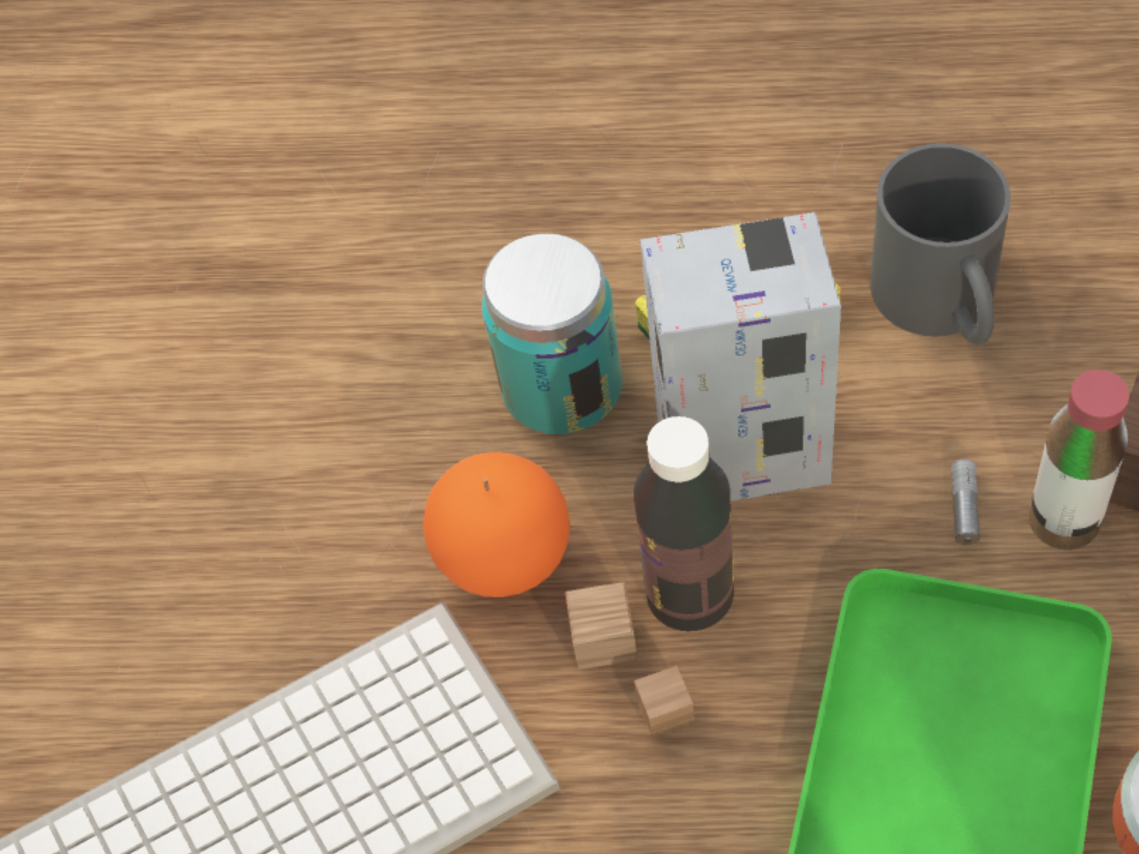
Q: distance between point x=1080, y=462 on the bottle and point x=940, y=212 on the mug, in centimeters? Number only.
24
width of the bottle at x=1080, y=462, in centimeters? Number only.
4.1
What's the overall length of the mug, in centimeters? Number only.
11.3
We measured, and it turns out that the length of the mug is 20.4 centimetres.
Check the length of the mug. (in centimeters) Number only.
20.4
